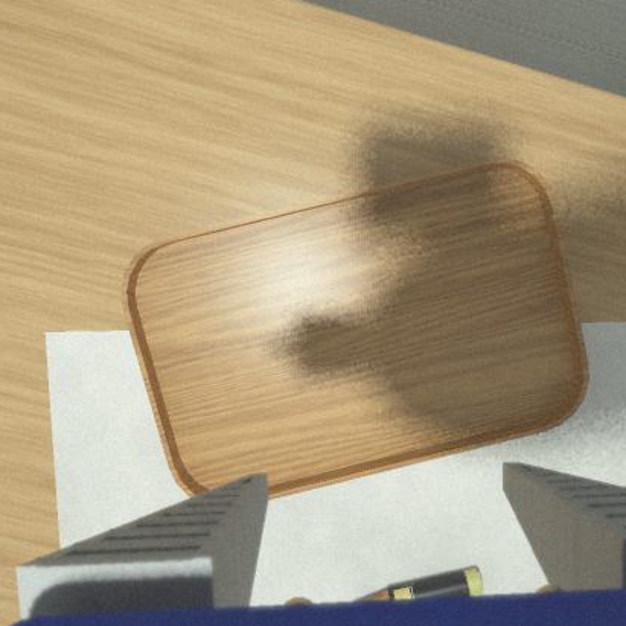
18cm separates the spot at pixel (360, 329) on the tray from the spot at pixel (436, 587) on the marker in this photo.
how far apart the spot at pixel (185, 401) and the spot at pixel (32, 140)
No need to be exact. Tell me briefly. It comes to 19cm.
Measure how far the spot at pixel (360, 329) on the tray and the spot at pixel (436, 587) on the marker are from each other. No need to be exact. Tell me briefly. I get 18cm.
